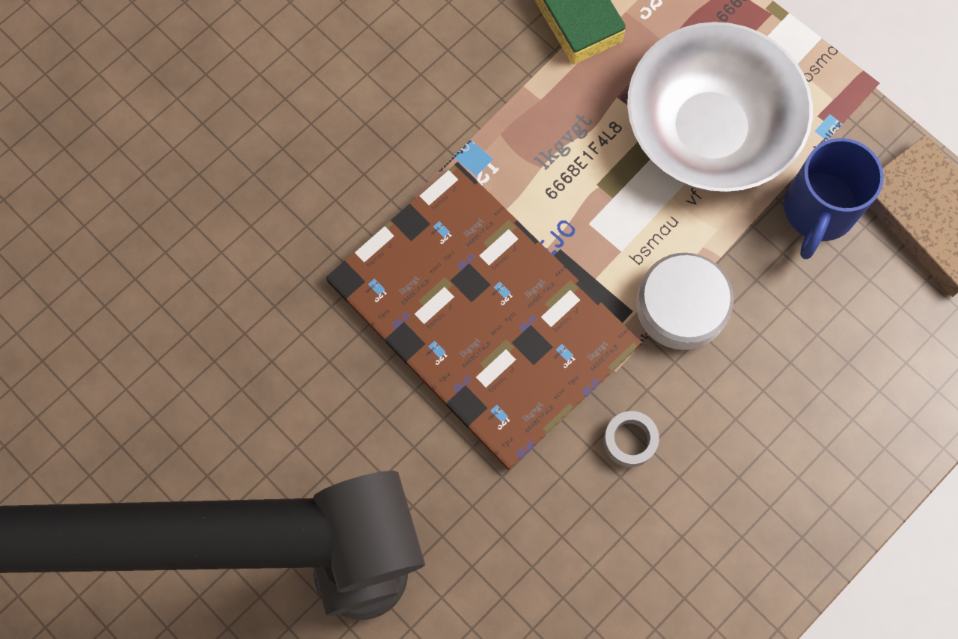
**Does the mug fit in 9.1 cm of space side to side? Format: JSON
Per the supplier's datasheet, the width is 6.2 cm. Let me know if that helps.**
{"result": true}

